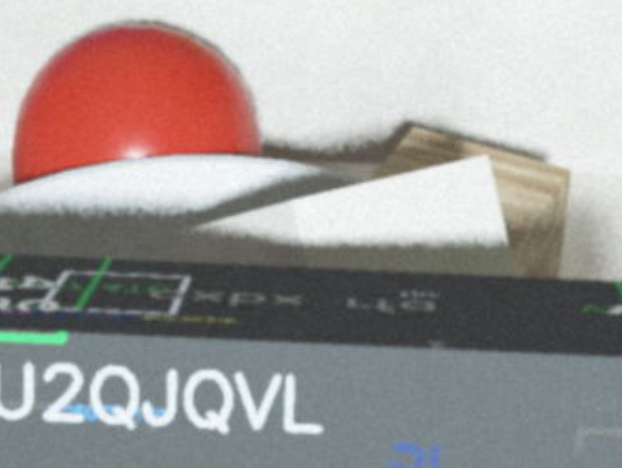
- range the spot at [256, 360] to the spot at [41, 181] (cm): 22
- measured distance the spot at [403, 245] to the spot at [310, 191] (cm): 8.6
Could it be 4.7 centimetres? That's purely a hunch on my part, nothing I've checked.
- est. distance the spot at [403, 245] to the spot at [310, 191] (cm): 8.6
